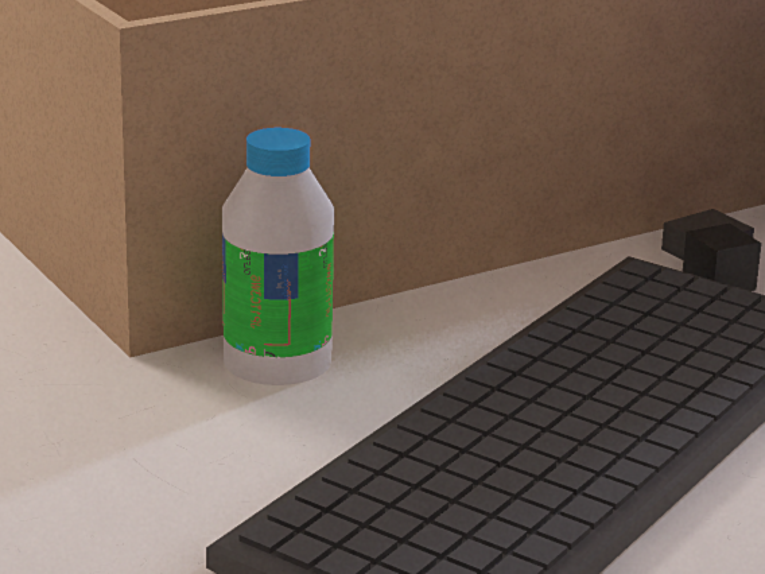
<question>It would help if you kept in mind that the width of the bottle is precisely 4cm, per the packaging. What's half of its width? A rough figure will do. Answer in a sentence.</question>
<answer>That would be 2cm.</answer>
